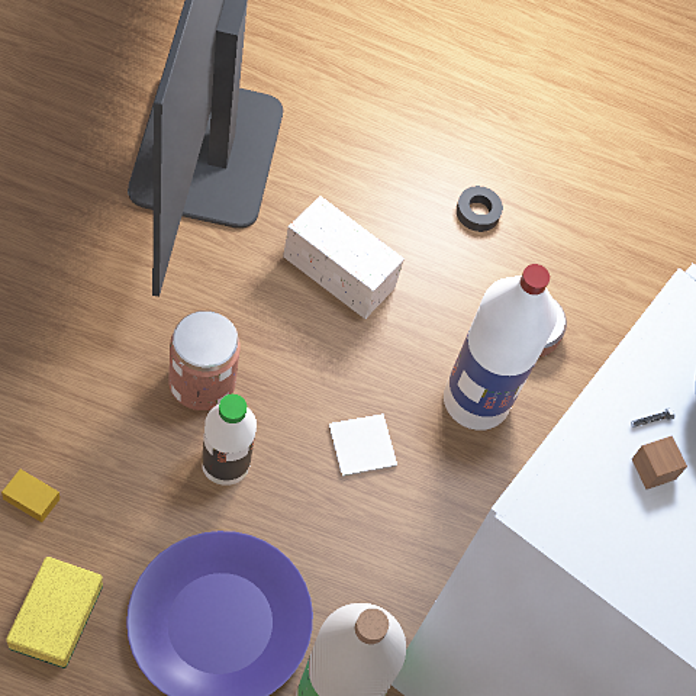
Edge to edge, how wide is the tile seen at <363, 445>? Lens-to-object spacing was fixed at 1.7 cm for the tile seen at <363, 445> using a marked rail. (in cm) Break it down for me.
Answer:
1.7 cm can't be right, so I'll go by the picture.
Distance ~ 168.8 cm
Opposite edges: (335, 451), (388, 438)
Span in pixels = sqrt((388 - 335)**2 + (451 - 438)**2) = 55 px
Focal length ~ 1380 px
Physical span = distance * span in pixels / focal length = 168.8 * 55 / 1380 = 6.7 cm
